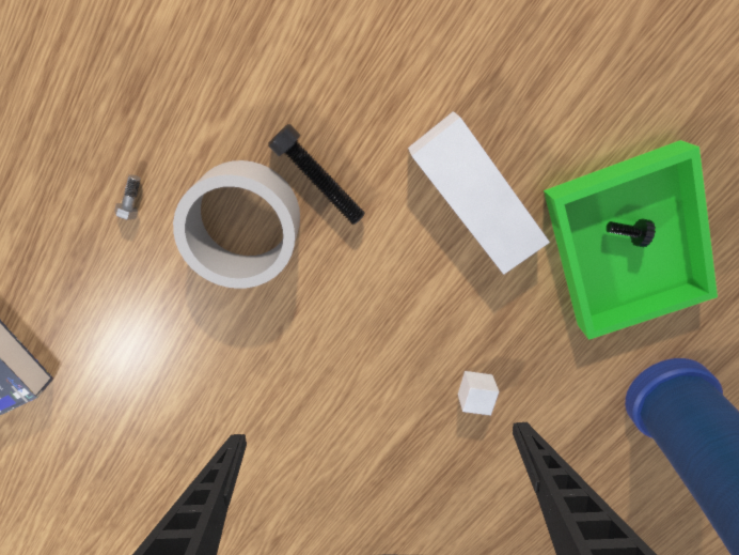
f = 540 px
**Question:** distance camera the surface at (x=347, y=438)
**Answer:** 57.2 centimetres.

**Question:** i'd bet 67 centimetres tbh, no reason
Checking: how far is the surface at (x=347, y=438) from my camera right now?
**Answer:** 57.2 centimetres.

